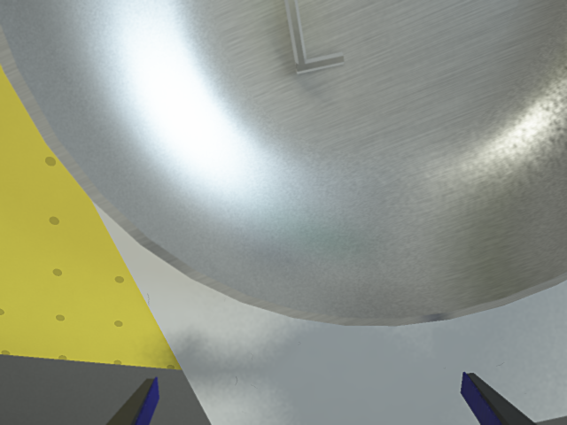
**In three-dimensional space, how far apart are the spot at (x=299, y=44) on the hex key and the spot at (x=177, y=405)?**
1556 mm.

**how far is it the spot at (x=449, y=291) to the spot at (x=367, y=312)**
27 mm.

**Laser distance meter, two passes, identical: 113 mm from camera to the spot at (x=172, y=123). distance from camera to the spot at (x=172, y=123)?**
113 mm.

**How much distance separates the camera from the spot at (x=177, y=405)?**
1416 mm.

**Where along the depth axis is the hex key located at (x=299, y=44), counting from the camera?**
115 mm.

